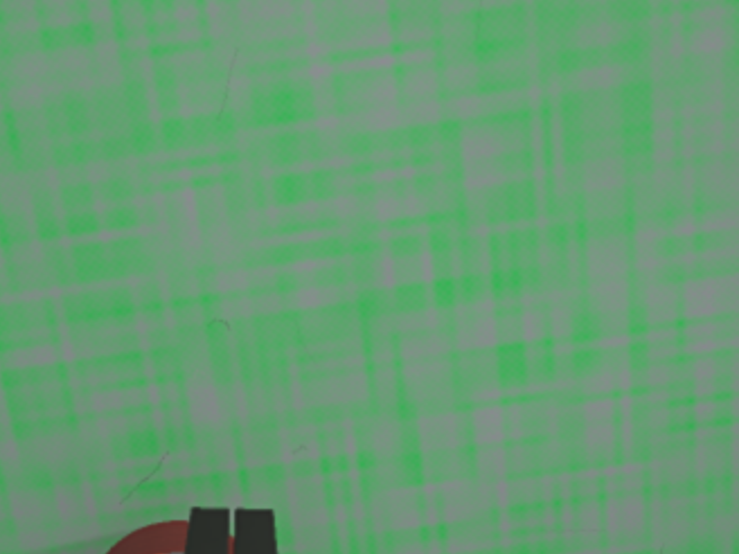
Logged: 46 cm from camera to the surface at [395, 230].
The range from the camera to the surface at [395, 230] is 46 cm.
